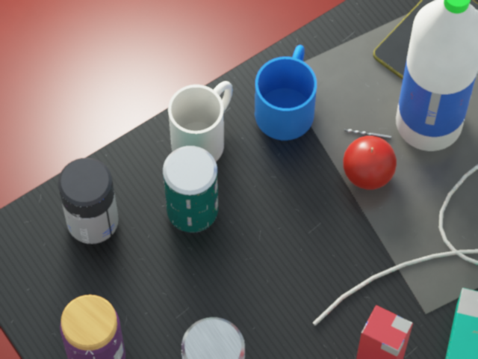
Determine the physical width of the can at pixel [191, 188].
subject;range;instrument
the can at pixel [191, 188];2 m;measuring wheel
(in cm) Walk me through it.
Distance from the camera ≈ 200.0 cm (as stated)
Edge pixels: (165, 190), (216, 188)
Size in pixels = √((216 − 165)² + (190 − 188)²) = 51 px
Focal length ≈ 1630 px
True size = distance from the camera × size in pixels / focal length = 200.0 × 51 / 1630 = 6.3 cm
